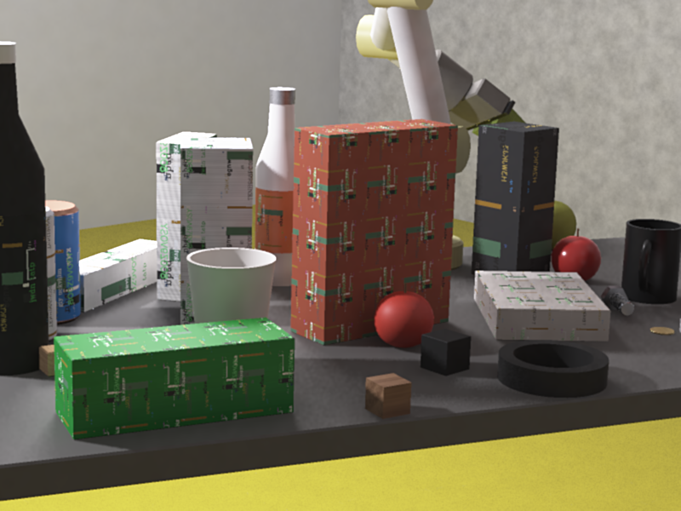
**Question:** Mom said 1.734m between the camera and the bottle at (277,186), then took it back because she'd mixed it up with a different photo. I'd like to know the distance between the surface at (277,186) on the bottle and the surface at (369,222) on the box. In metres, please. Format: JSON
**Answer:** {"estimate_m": 0.228}

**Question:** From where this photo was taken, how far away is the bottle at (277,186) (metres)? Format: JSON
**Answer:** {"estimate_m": 1.525}

